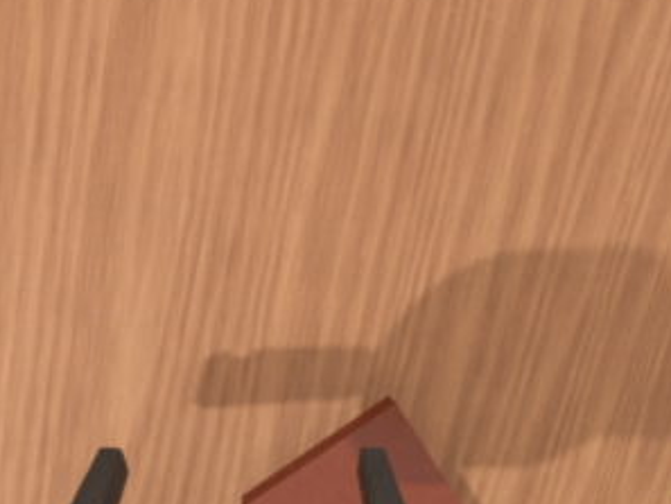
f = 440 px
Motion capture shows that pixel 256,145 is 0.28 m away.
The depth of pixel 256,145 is 0.28 m.
